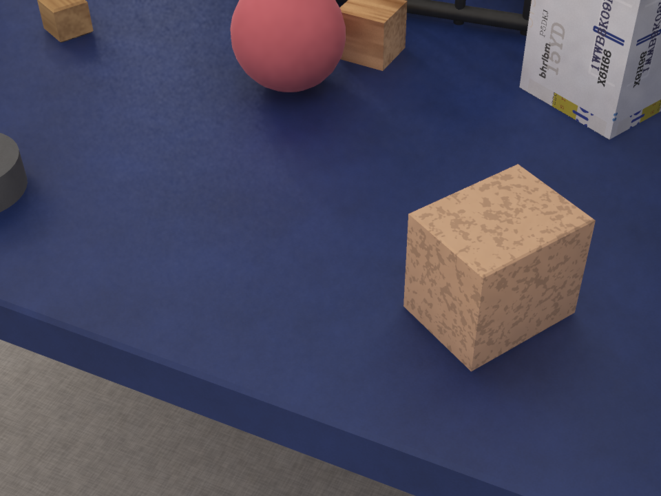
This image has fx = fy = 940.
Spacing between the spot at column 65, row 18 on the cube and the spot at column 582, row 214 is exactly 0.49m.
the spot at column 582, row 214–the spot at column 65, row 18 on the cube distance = 0.49m
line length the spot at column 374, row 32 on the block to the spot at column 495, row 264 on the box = 0.33m
